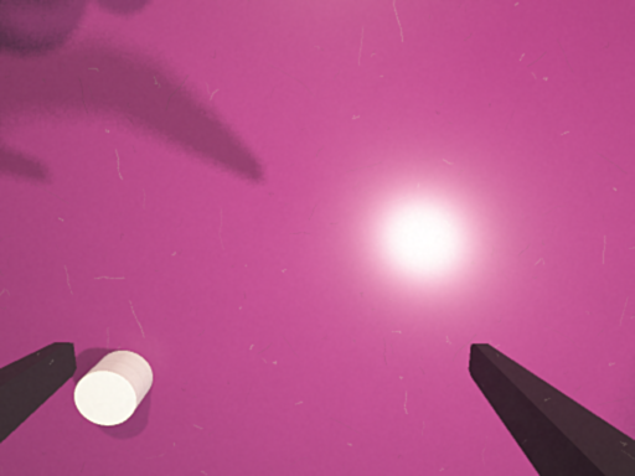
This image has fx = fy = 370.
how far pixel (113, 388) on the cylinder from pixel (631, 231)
Around 350mm
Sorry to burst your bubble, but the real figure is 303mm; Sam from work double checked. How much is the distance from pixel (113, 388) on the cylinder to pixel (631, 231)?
303mm
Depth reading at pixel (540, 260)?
Around 216mm
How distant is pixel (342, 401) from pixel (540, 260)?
Around 144mm
